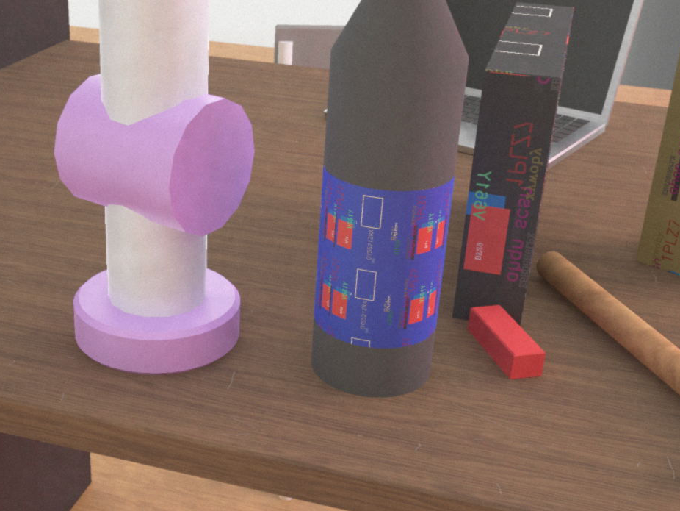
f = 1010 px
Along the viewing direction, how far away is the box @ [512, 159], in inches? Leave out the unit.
29.5
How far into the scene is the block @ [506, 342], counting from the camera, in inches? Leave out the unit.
29.2
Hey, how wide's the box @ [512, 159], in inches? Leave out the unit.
2.1
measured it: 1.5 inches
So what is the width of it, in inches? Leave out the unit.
1.5
